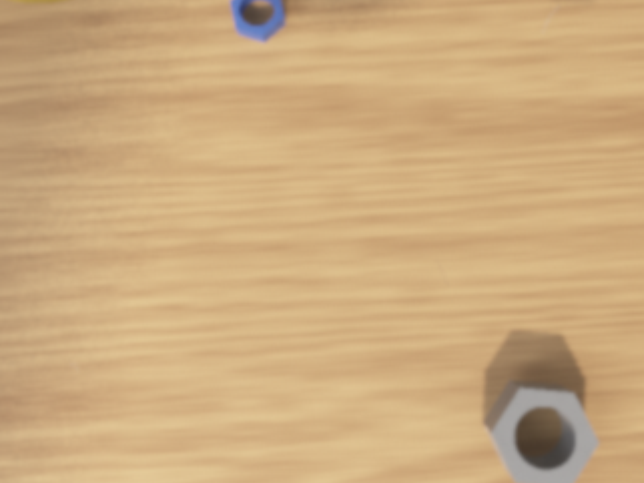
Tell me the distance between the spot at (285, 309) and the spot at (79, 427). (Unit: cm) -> 4.5 cm.
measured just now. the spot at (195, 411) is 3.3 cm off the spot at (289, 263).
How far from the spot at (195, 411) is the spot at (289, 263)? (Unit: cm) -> 3.3 cm.
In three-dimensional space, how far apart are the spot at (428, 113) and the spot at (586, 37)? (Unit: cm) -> 3.5 cm.
